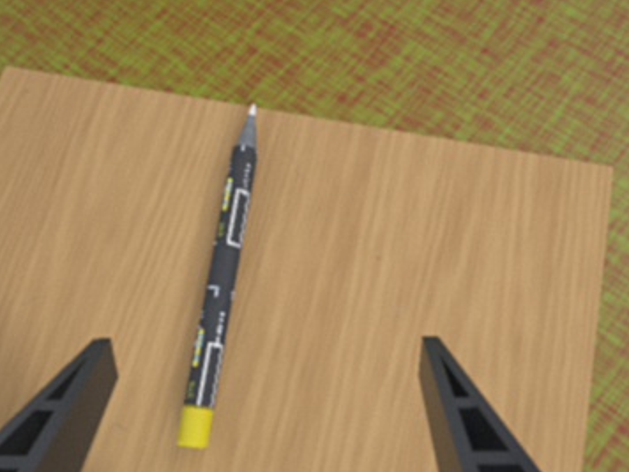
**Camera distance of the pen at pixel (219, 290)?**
around 20.1 cm

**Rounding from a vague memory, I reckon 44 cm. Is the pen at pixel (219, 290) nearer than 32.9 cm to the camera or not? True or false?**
true

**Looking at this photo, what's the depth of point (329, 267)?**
around 21 cm

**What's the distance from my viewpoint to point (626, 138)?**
around 21.6 cm

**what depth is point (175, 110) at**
around 24 cm

